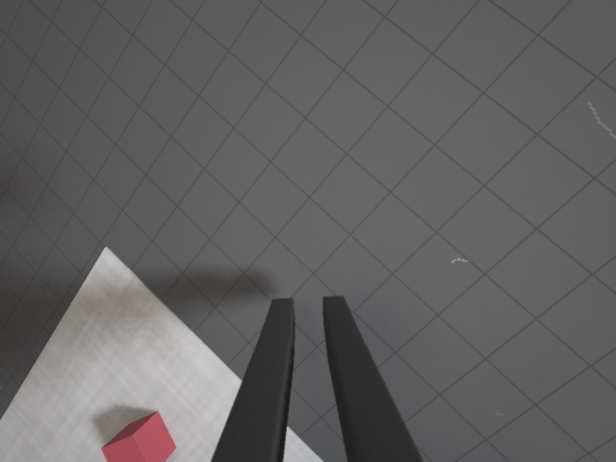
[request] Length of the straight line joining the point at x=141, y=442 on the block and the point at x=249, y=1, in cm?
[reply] 22.4
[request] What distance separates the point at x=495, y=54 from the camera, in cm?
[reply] 10.2
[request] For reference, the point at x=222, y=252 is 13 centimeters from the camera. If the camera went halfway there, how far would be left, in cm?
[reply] 6.5
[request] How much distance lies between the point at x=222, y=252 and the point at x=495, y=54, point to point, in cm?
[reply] 13.7
